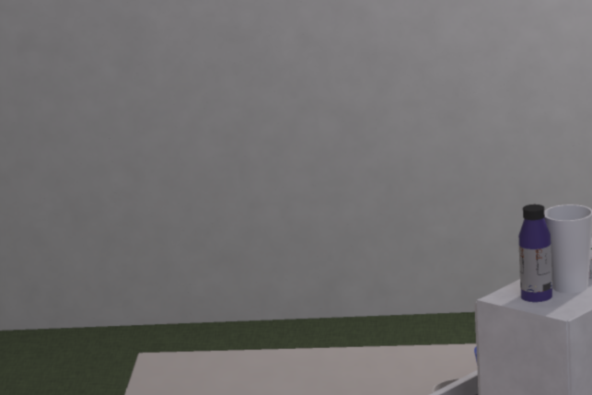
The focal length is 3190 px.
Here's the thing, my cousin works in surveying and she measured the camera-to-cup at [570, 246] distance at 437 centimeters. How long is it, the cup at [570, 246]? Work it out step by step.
Distance = 437.0 cm (from the question)
Edges: (568, 204), (568, 293)
Size in the image = 293 − 204 = 89 px
Actual size = distance × size in the image ÷ focal length = 437.0 × 89 ÷ 3190 = 12.2 cm
